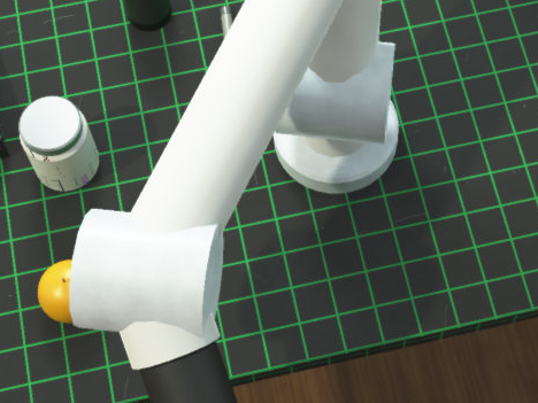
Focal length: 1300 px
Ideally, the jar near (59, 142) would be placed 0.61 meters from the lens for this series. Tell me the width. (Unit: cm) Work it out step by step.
Depth ~ 132.1 cm
Opposite edges: (28, 158), (87, 129)
Span in the image = sqrt((87 - 28)**2 + (158 - 129)**2) = 66 px
Actual span = depth * span in the image / focal length = 132.1 * 66 / 1300 = 6.7 cm
